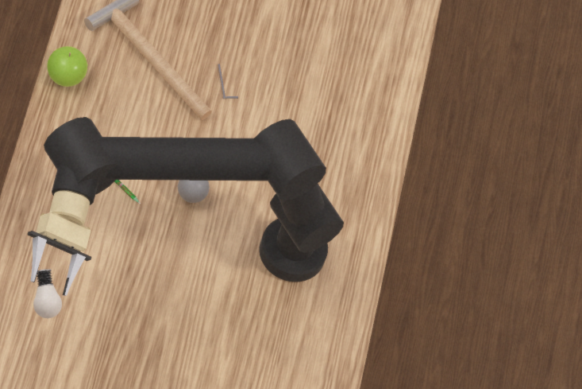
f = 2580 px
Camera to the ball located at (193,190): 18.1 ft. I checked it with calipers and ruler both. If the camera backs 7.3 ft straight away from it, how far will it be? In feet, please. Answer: 25.4 ft
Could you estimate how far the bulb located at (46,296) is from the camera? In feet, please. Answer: 16.3 ft
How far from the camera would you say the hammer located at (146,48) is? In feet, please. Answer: 18.8 ft
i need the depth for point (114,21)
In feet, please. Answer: 18.9 ft
